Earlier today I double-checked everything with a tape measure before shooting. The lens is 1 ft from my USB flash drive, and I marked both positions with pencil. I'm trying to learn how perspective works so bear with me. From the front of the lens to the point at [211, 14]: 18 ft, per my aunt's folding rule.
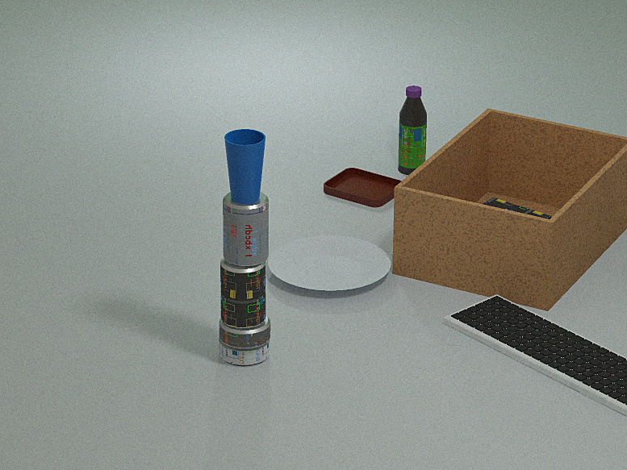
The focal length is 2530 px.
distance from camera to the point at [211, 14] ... 18 ft
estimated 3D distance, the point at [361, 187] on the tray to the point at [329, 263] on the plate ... 1 ft
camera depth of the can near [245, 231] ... 13 ft
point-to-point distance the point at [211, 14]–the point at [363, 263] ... 4 ft
